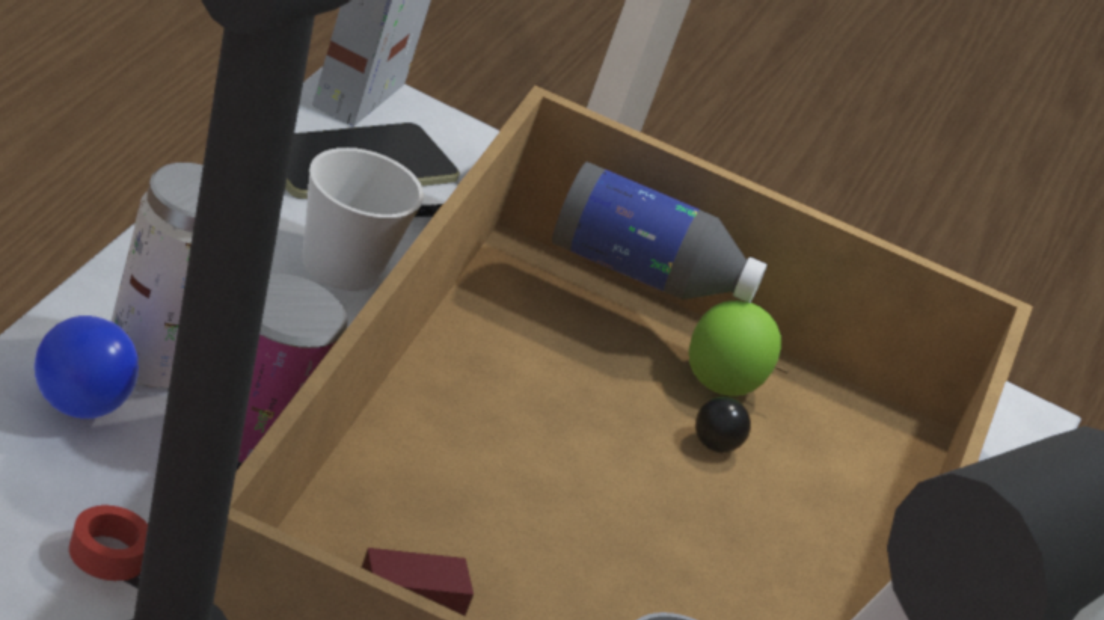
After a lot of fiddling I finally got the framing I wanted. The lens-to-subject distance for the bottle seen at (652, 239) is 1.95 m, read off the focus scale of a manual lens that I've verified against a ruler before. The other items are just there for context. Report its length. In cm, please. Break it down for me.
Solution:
Distance ≈ 195.0 cm (from the question)
Opposite edges: (565, 200), (757, 283)
Size in pixels = sqrt((757 - 565)^2 + (283 - 200)^2) = 209 px
Focal length ≈ 2710 px
Physical size = distance * size in pixels / focal length = 195.0 * 209 / 2710 = 15.0 cm
